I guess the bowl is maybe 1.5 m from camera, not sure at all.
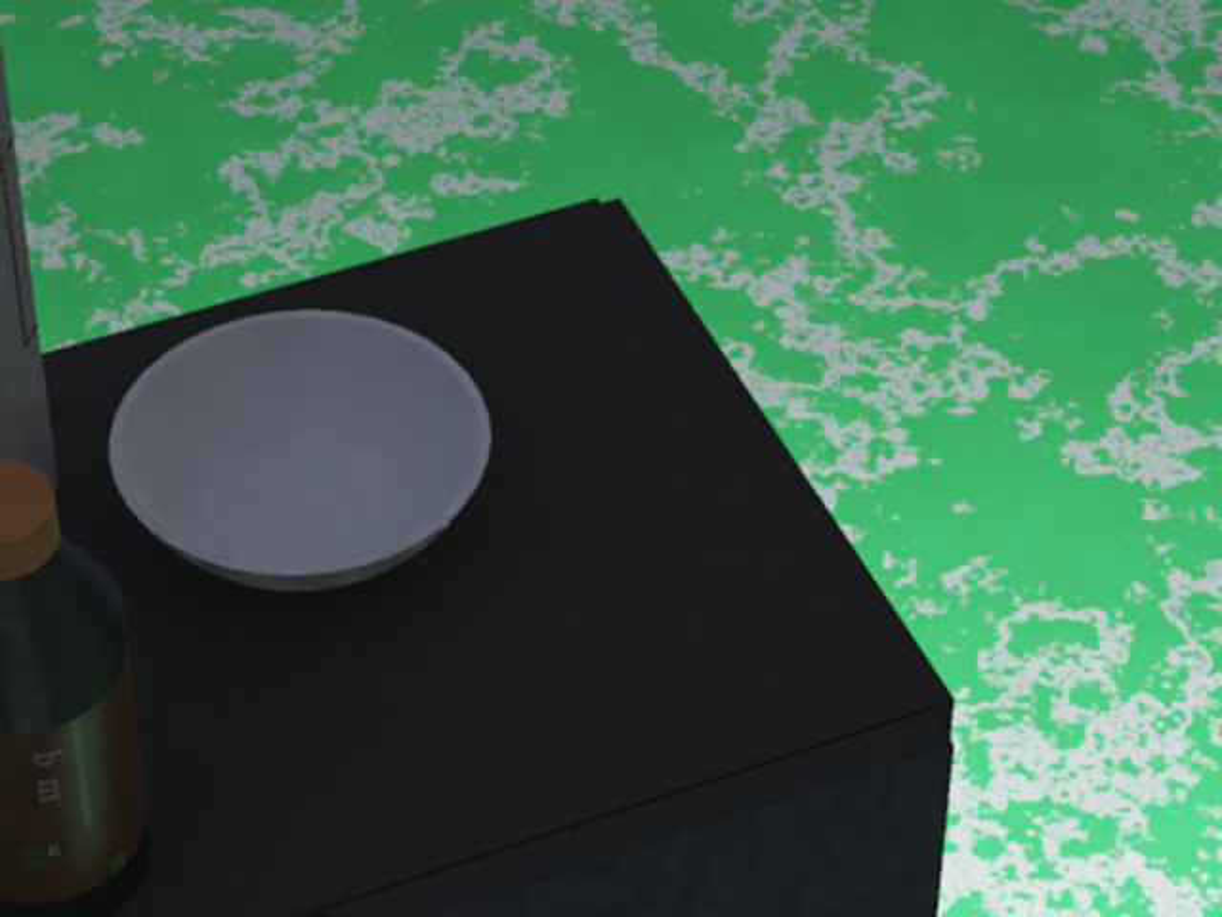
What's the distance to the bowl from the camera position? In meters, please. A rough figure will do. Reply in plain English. In camera coordinates, the bowl has a depth of 1.2 m.
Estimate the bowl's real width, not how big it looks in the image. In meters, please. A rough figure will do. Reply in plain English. Edge to edge, the bowl spans 0.1 m.
